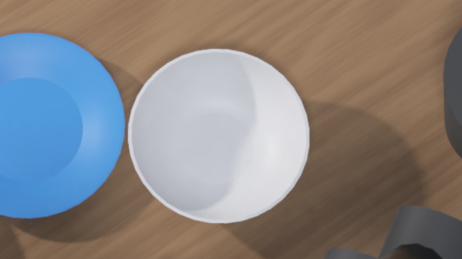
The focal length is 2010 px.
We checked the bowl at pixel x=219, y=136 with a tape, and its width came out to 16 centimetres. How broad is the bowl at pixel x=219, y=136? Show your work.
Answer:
True size = 16.0 cm (as stated)
So the width is 16.0 cm.
